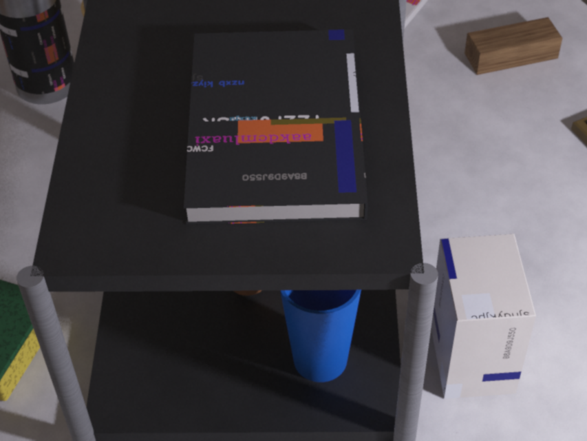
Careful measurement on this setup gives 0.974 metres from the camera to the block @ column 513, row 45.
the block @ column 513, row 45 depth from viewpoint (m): 0.974
